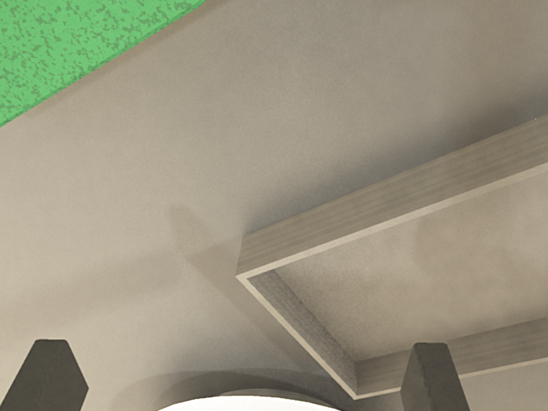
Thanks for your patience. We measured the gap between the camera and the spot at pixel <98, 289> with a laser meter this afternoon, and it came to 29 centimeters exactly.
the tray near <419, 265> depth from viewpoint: 24.4 centimeters.
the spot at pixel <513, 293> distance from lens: 25.2 centimeters.
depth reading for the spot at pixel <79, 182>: 23.1 centimeters.
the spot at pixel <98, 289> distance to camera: 29 centimeters.
